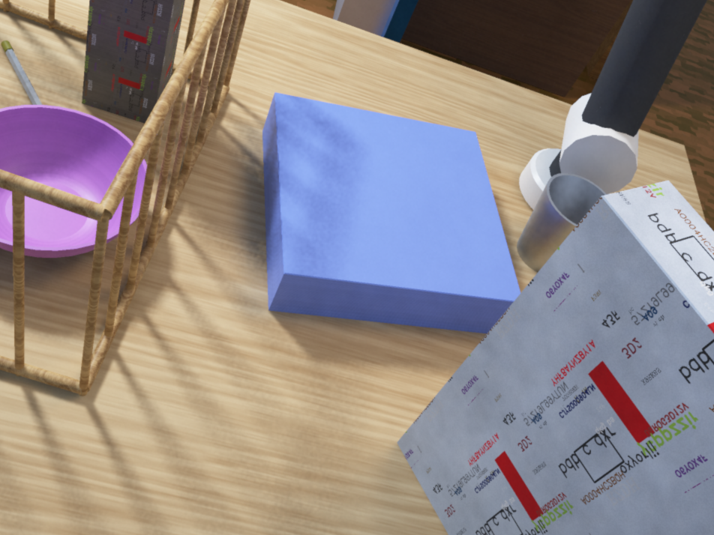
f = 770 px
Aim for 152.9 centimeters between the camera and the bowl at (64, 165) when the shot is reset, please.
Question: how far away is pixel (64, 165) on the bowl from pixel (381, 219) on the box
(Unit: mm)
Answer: Roughly 286 mm.

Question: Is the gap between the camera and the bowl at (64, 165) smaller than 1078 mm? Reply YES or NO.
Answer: YES.

